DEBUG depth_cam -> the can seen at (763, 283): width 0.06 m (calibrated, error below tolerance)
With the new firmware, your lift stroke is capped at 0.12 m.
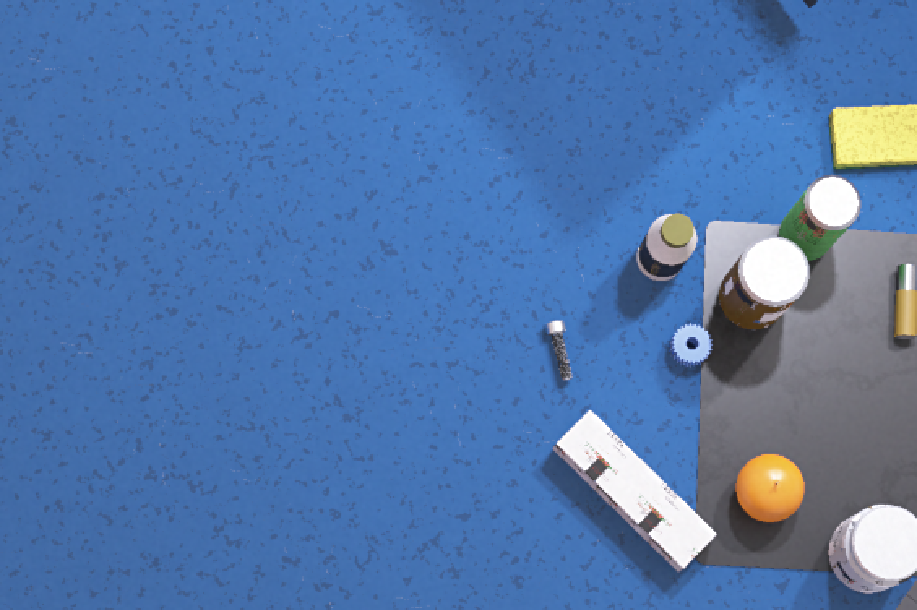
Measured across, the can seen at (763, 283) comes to 0.06 m.
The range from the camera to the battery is 2.27 m.
